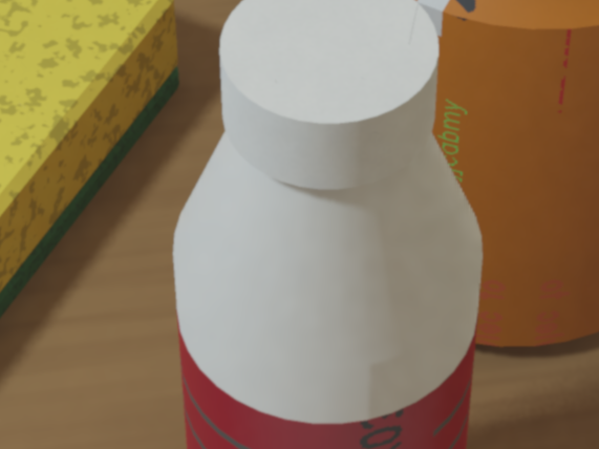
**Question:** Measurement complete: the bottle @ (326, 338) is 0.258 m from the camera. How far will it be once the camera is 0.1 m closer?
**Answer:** 0.158 m

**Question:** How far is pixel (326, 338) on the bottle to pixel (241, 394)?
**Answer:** 0.017 m

